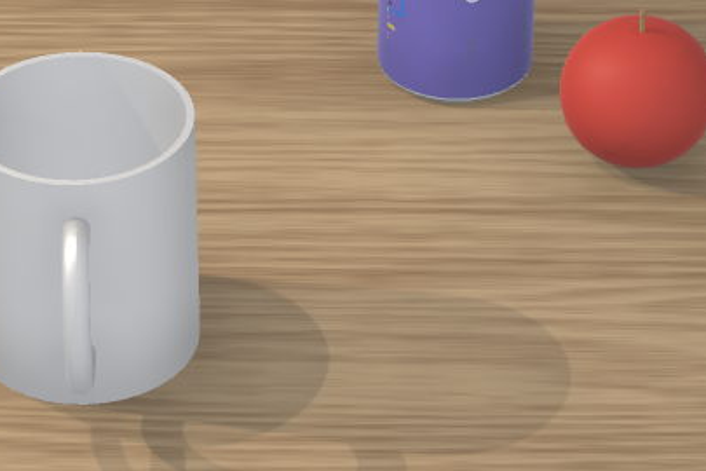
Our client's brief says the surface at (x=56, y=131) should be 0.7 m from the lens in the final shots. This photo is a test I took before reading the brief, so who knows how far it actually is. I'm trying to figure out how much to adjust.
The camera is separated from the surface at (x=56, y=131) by 1.4 m.
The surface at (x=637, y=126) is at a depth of 1.5 m.
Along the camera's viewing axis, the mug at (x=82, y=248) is 1.3 m out.
